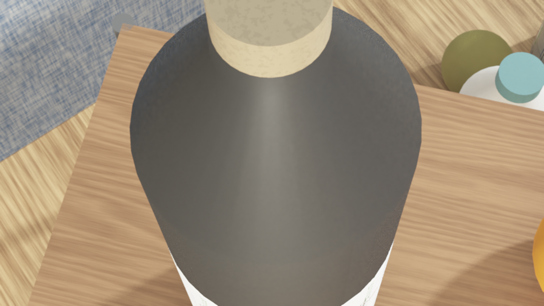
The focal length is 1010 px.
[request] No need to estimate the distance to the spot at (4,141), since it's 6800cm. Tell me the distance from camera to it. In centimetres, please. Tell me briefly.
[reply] Roughly 107.1cm. The 6800cm figure must have the wrong number or unit.
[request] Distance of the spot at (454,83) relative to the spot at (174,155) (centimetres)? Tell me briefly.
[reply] About 54.6cm apart.
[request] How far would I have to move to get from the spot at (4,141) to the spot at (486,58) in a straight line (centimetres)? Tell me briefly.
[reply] Approximately 54.1cm.
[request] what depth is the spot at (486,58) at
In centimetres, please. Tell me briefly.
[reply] 77.8cm from the camera.
